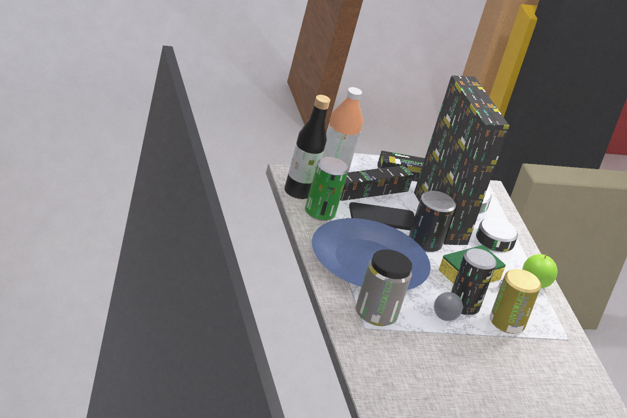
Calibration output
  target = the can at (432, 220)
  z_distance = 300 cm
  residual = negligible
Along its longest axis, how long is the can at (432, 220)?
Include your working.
Depth ≈ 300.0 cm (your figure)
Opposite edges: (422, 248), (441, 192)
Apparent size = √((441 - 422)² + (248 - 192)²) = 59 px
Focal length ≈ 1610 px
Physical size = depth · apparent size / focal length = 300.0 · 59 / 1610 = 11.0 cm
